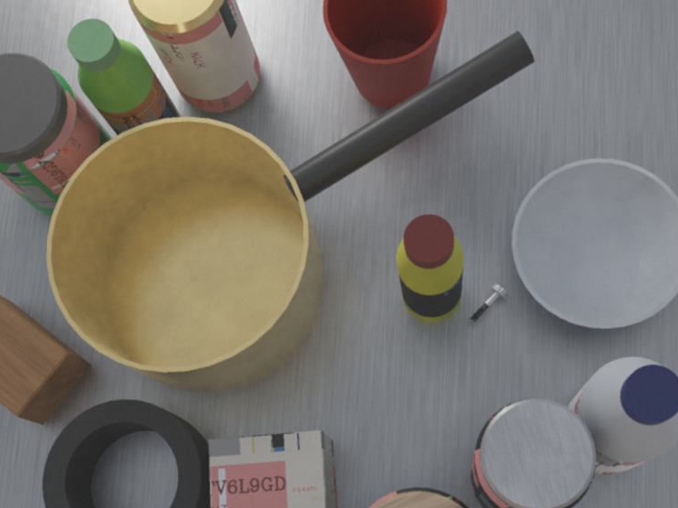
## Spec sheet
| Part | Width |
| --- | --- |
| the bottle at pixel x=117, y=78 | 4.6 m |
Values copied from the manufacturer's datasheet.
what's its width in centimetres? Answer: 4.6 m can't be right. It looks like about 4.6cm.
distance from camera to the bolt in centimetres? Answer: 67.4cm.
